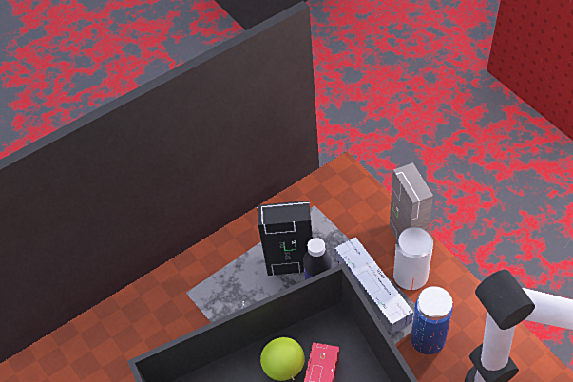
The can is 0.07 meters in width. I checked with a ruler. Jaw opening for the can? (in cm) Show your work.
Actual size ≈ 7.0 cm (as stated)
No estimate is needed, so the answer is 7.0 cm.
